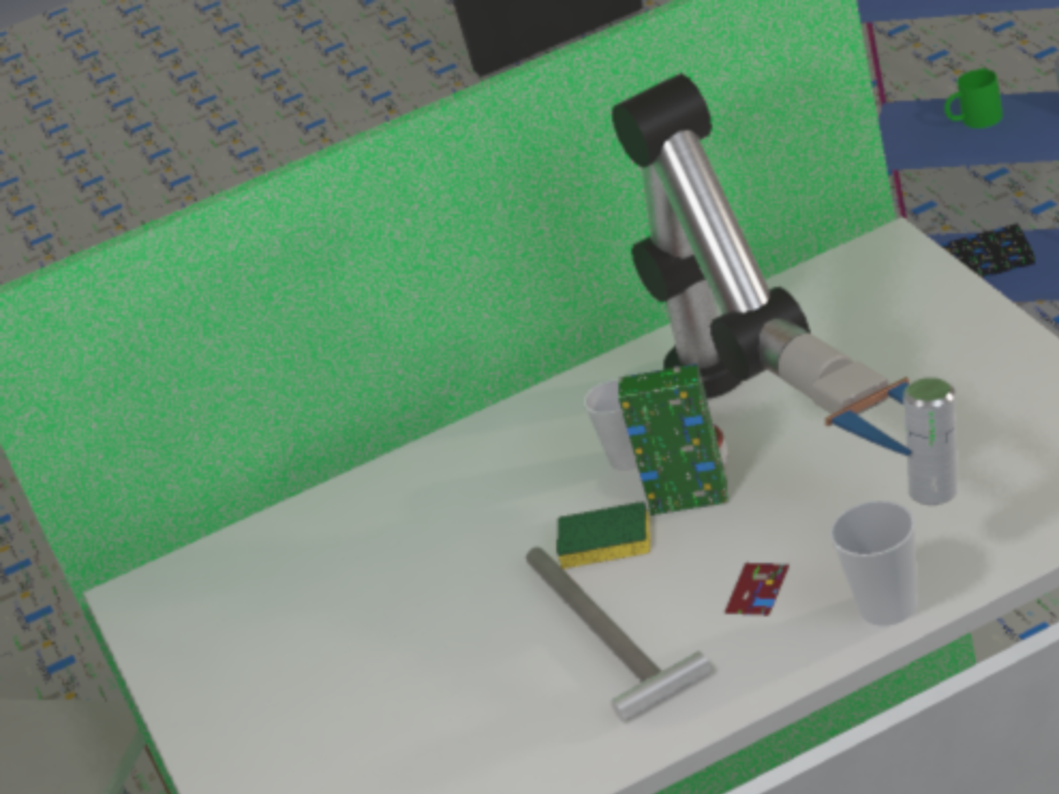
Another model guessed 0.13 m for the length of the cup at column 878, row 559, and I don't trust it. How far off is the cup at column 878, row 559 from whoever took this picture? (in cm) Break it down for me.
True size ≈ 13.1 cm
Edges: (871, 501), (876, 623)
Size in the image = √((876 - 871)² + (623 - 501)²) = 122 px
Focal length ≈ 2390 px
Depth = focal length · true size / size in the image = 2390 · 13.1 / 122 = 256.6 cm
